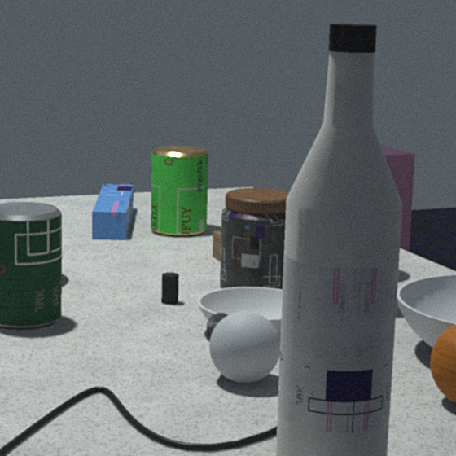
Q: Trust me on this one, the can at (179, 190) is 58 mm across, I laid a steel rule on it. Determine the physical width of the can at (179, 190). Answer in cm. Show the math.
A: Physical size: about 5.8 cm (your figure)
There's nothing to calculate: the width is 5.8 cm.
